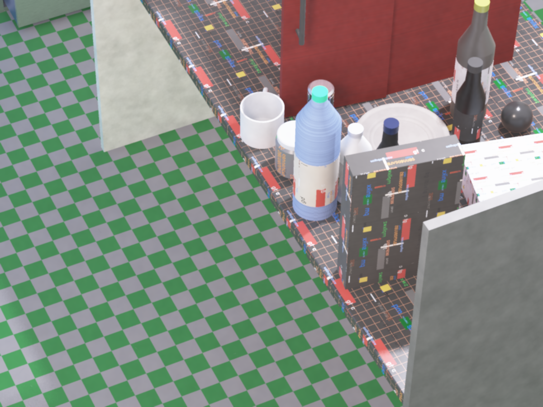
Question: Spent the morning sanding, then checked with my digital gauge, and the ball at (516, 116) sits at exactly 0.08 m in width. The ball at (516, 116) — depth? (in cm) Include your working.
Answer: Physical span ≈ 8.0 cm (your figure)
Edges: (502, 124), (531, 109)
Apparent span = √((531 − 502)² + (124 − 109)²) = 33 px
Focal length ≈ 1850 px
Distance from the camera = focal length × physical span ÷ apparent span = 1850 × 8.0 ÷ 33 = 448.5 cm
